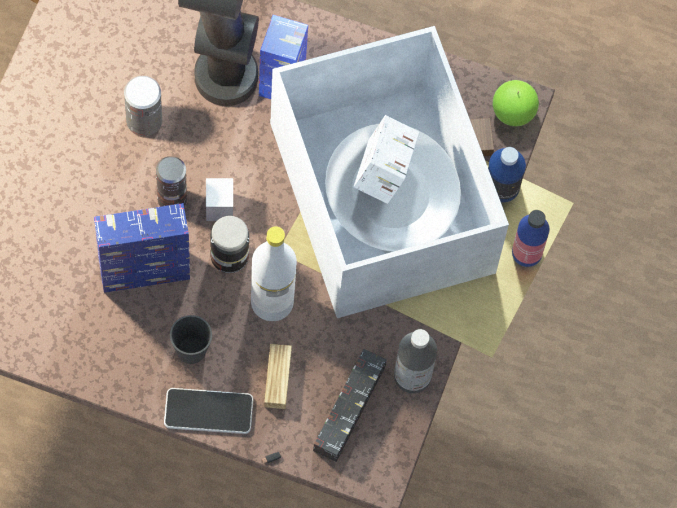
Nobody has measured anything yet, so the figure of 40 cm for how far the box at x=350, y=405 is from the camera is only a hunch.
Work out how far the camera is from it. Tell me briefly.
Approximately 449 cm.

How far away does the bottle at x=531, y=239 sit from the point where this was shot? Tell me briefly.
Close to 454 cm.

